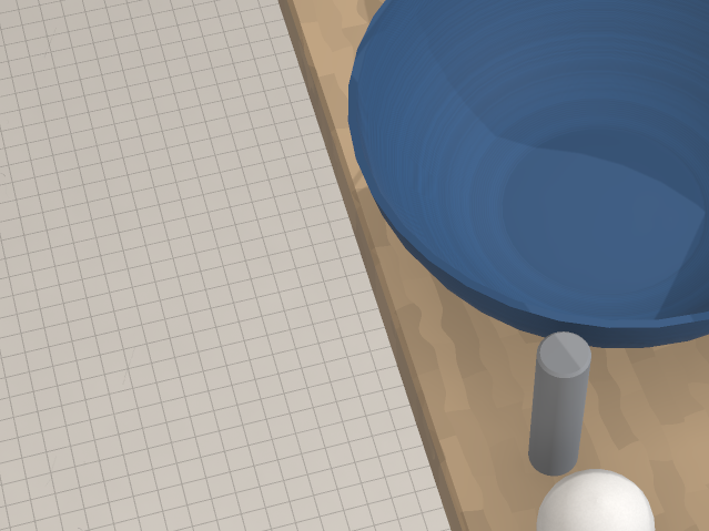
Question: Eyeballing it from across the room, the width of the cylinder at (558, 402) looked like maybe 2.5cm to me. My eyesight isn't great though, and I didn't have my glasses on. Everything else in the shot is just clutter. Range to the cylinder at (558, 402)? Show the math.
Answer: Actual size ≈ 1.7 cm
Edges: (532, 400), (584, 407)
Size in the image = √((584 − 532)² + (407 − 400)²) = 52 px
Focal length ≈ 1850 px
Distance = focal length × actual size ÷ size in the image = 1850 × 1.7 ÷ 52 = 60.5 cm
